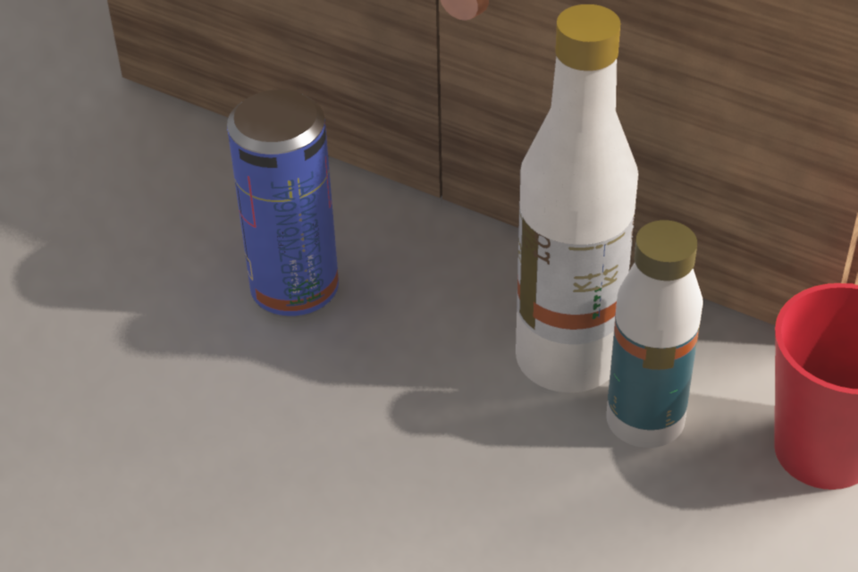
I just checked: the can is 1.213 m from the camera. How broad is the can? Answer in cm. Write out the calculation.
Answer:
Distance ~ 121.3 cm (your figure)
Edges: (238, 209), (330, 196)
Size in pixels = sqrt((330 - 238)**2 + (209 - 196)**2) = 93 px
Focal length ~ 1580 px
Real size = distance * size in pixels / focal length = 121.3 * 93 / 1580 = 7.1 cm
